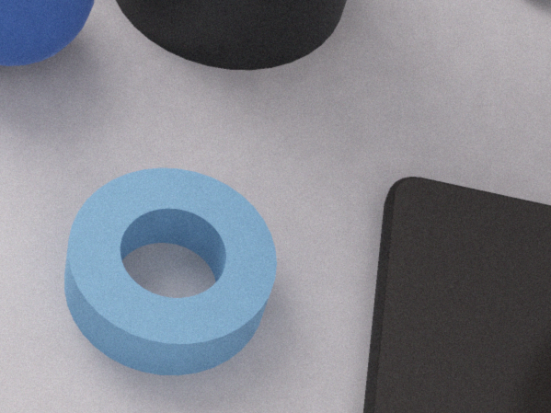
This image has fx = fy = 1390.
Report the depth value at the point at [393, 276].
17.3 inches
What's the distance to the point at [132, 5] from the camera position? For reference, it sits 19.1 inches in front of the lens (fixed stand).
19.1 inches
